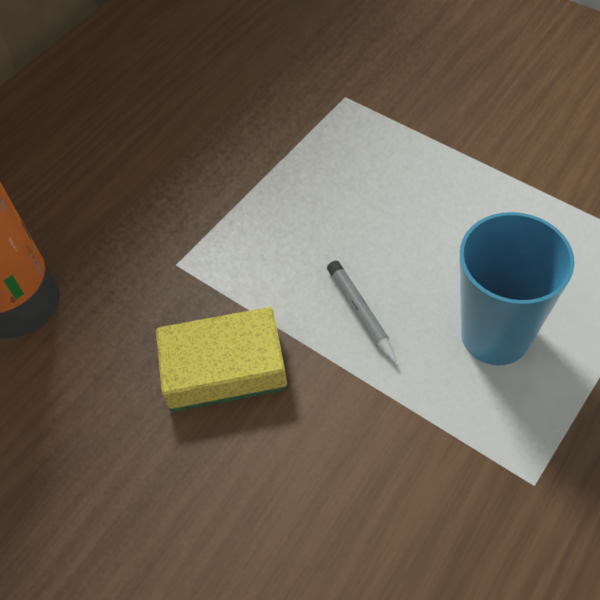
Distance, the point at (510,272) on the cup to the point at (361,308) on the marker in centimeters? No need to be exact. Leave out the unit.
13
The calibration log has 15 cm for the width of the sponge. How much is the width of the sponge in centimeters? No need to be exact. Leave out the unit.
15
